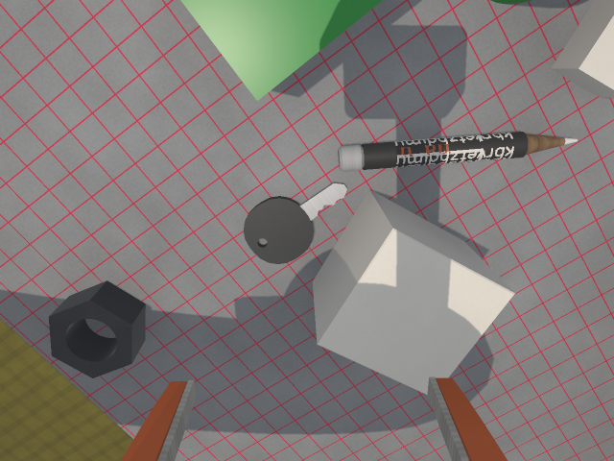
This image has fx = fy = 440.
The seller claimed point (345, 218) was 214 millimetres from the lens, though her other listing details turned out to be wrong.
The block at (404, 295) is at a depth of 139 millimetres.
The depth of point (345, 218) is 178 millimetres.
